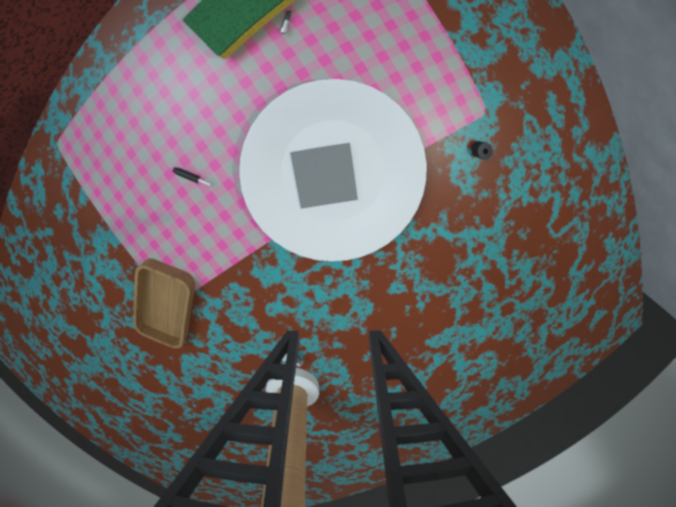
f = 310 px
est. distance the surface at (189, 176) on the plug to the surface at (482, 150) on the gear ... 0.35 m.
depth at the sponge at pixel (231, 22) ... 0.25 m.
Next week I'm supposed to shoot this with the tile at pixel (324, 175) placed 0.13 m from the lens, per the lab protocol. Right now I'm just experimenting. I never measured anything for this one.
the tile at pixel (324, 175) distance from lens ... 0.35 m.
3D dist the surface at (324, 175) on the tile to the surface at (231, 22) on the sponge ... 0.21 m.
